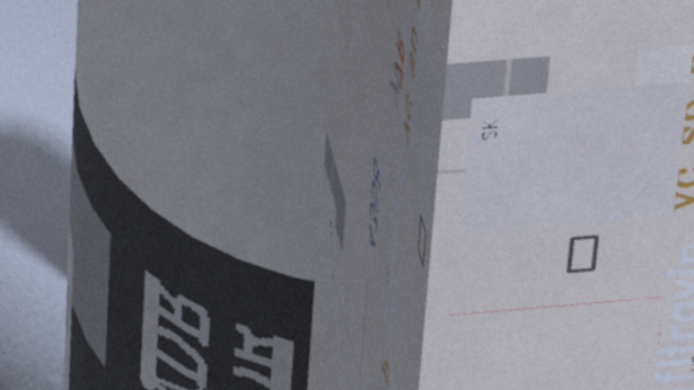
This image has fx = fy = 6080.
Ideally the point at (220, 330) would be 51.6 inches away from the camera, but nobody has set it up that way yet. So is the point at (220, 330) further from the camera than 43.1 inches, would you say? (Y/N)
N

